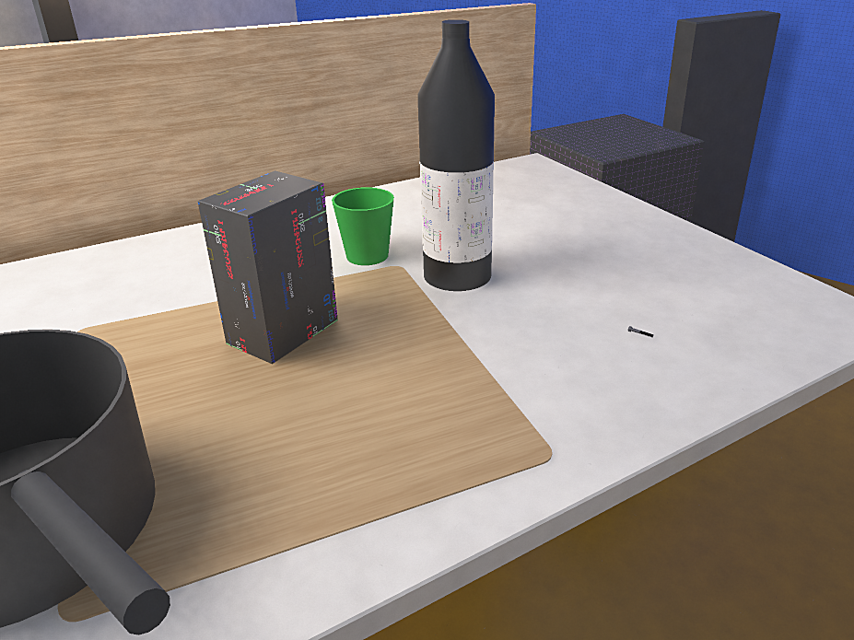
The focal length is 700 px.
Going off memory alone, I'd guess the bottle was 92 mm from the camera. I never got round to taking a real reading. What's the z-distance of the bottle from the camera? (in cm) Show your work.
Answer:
True span ~ 8.4 cm
Edge pixels: (420, 155), (493, 155)
Apparent span = 493 - 420 = 73 px
Distance = focal length * true span / apparent span = 700 * 8.4 / 73 = 80.5 cm
